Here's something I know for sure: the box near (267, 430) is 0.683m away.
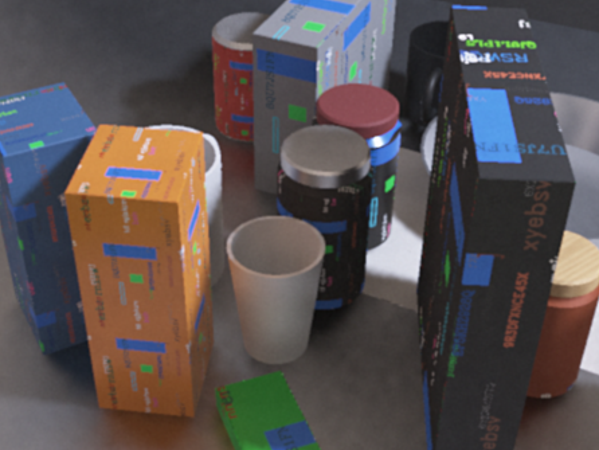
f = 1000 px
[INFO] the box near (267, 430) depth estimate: 0.683m
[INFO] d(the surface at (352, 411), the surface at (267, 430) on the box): 0.073m
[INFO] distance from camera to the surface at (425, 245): 0.772m
